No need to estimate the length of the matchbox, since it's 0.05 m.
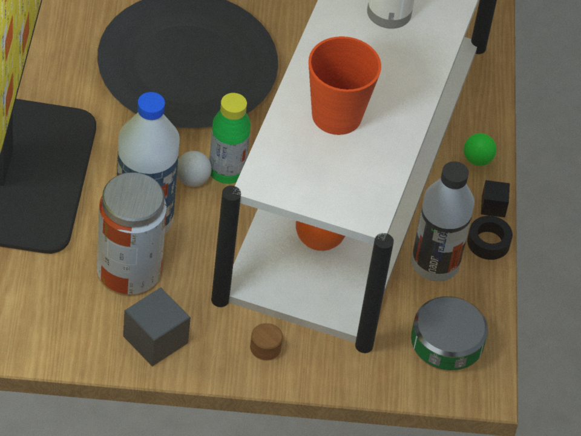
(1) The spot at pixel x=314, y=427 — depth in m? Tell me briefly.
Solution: Roughly 3.58 m.
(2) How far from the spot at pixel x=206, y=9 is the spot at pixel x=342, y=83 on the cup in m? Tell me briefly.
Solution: Around 0.39 m, point to point.
